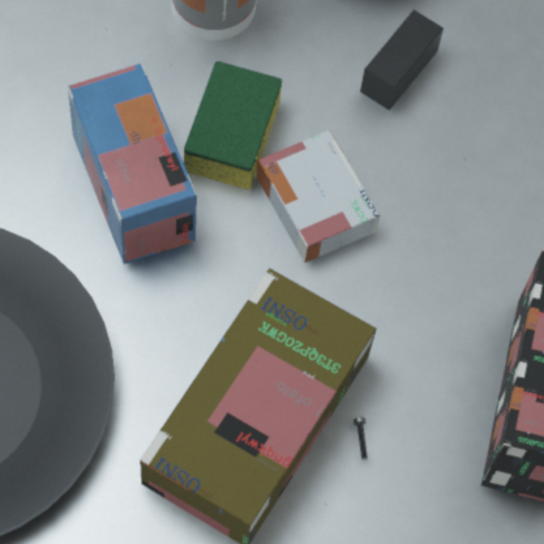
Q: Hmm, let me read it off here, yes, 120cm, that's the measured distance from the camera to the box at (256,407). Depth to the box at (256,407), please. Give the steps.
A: Distance from the camera: about 120.0 cm (from the question)
Answer: 120.0 cm
